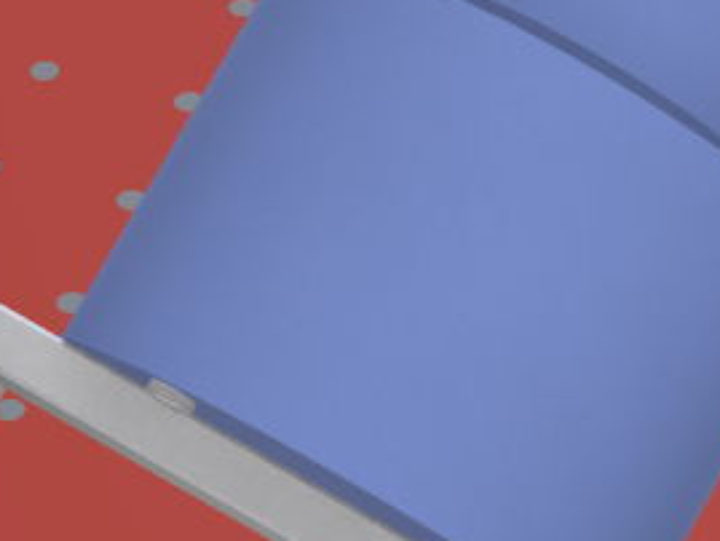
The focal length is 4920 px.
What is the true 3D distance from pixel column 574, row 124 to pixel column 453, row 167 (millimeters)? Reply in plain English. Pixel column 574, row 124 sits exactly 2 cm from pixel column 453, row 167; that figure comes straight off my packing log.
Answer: It comes to 20mm.
